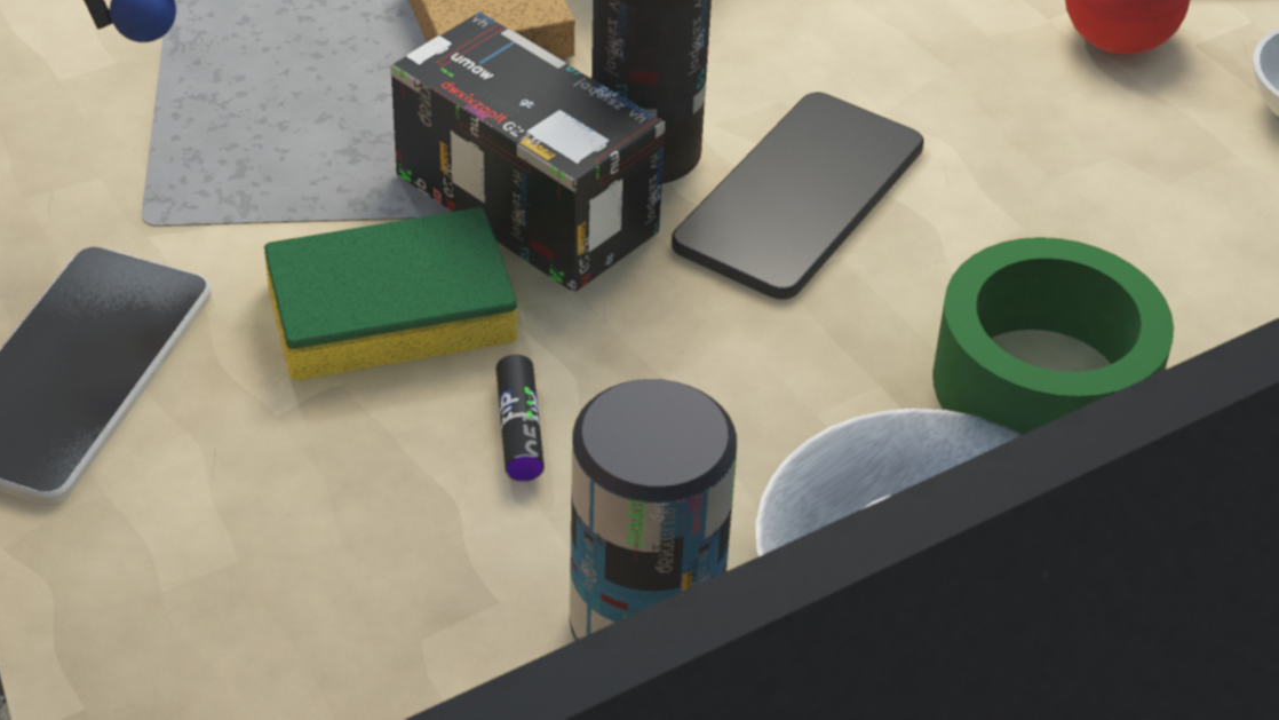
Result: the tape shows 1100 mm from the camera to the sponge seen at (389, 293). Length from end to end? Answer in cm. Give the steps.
Depth = 110.0 cm, as given
Edges: (275, 312), (506, 272)
Apparent size = sqrt((506 - 275)^2 + (312 - 272)^2) = 234 px
Focal length: about 2320 px
Real size = depth * apparent size / focal length = 110.0 * 234 / 2320 = 11.1 cm
